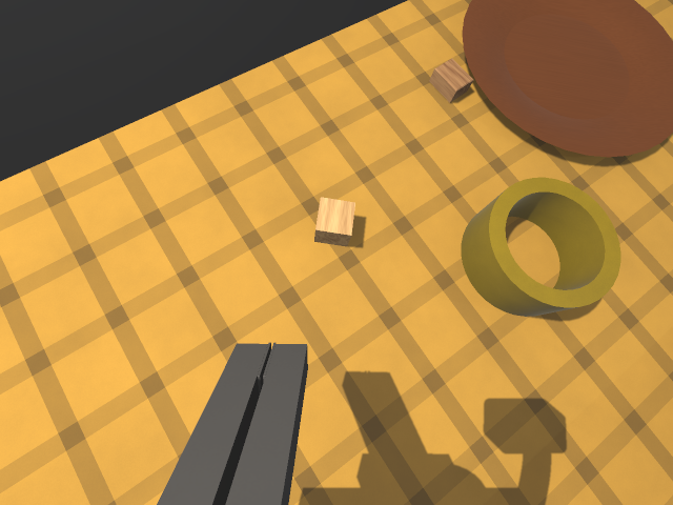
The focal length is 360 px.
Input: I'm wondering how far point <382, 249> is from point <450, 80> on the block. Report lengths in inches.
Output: 7 in
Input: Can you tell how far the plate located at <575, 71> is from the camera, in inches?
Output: 14.6 in
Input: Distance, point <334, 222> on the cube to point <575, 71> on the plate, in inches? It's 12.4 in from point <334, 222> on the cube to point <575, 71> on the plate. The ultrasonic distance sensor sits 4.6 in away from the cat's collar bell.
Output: 12.4 in
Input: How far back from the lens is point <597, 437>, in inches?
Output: 10.6 in
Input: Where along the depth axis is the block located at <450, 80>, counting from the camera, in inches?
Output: 13.2 in
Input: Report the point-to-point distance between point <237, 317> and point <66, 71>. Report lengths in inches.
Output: 23.7 in
